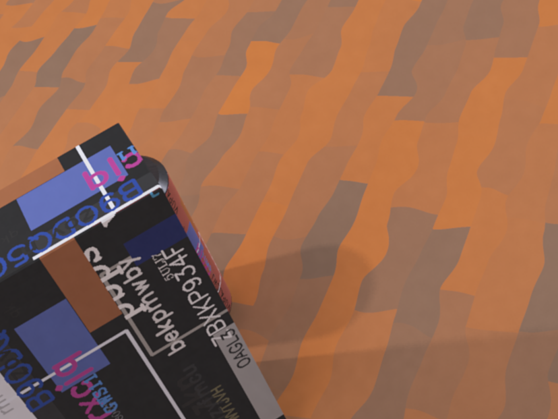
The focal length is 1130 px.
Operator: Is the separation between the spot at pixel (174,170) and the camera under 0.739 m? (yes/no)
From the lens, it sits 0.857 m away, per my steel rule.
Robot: No.
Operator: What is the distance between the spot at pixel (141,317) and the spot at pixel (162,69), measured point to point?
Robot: Roughly 0.434 m.
